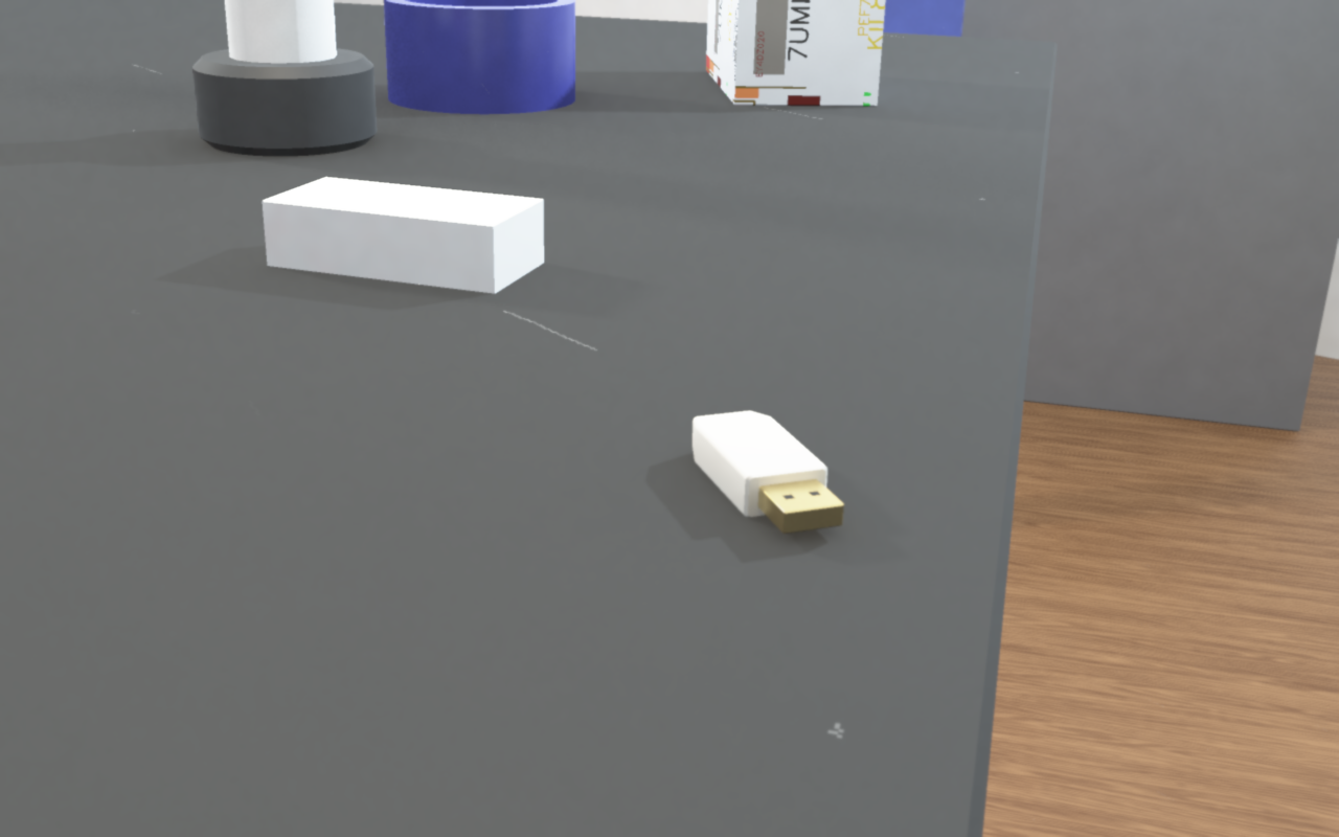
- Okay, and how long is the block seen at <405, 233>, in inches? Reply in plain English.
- About 3.2 inches, I think.
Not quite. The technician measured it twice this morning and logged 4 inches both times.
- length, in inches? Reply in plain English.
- According to the information above, 4 inches.
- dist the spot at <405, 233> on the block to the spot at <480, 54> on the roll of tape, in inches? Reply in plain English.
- It comes to 13.9 inches.
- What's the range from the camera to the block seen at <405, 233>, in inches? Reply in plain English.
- The camera is 19.7 inches from the block seen at <405, 233>.
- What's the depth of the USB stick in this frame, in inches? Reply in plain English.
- Depth: 13.1 inches.
